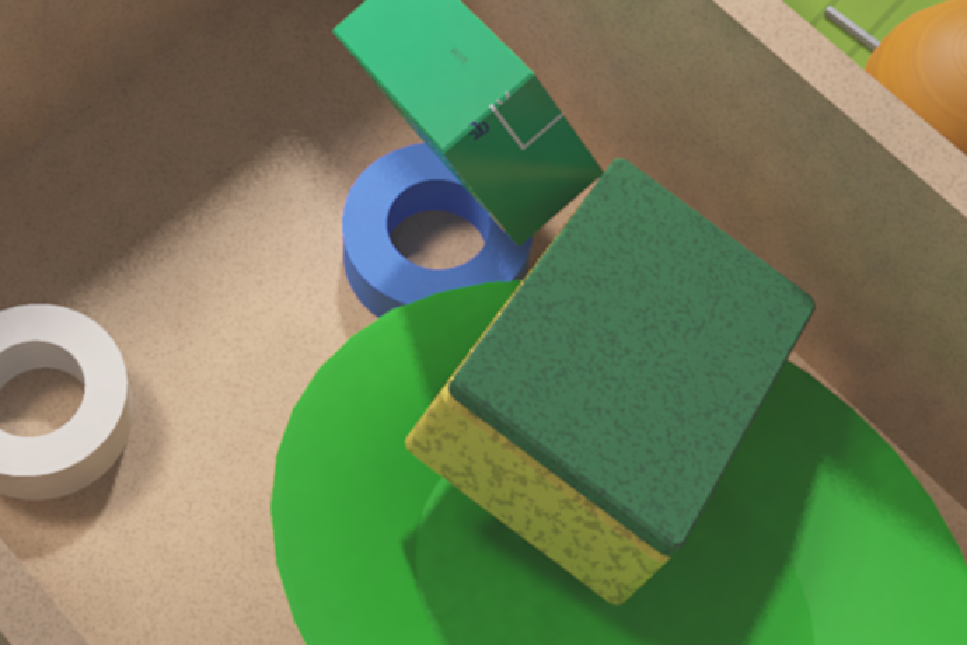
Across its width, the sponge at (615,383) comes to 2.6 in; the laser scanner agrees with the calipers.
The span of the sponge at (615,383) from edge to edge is 2.6 in.
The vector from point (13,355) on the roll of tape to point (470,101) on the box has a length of 6.6 in.
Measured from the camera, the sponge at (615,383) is 18.5 in away.
